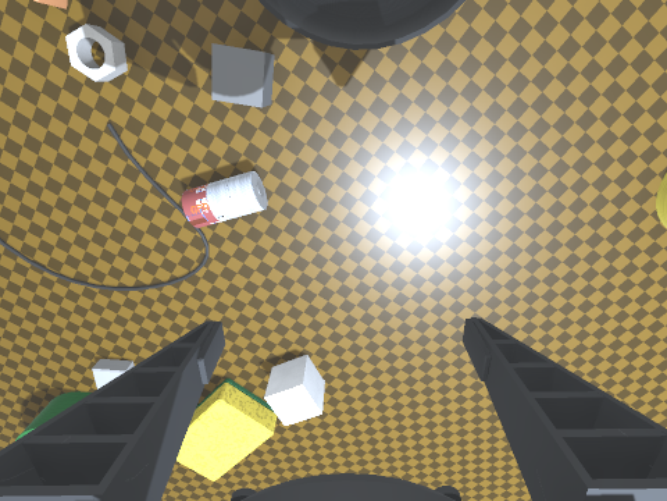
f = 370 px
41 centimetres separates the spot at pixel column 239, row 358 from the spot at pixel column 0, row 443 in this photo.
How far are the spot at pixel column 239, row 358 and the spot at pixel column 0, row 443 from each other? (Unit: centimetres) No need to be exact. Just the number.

41

